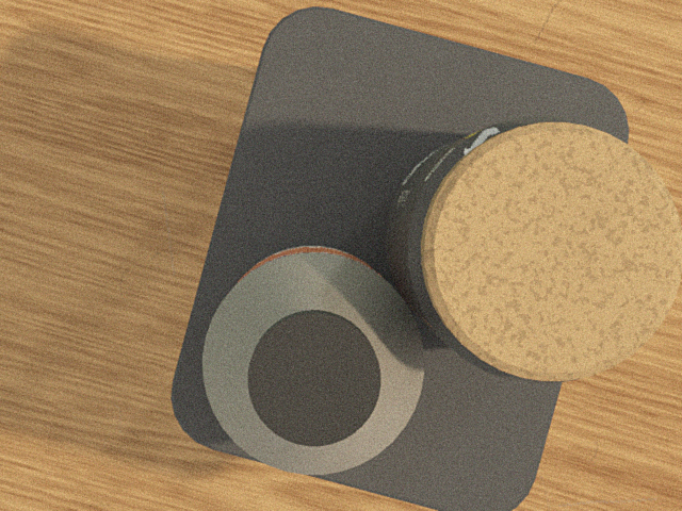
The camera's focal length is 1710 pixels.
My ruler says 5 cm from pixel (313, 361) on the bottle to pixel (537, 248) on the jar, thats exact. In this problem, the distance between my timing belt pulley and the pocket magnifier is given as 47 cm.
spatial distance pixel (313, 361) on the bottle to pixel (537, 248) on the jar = 5 cm
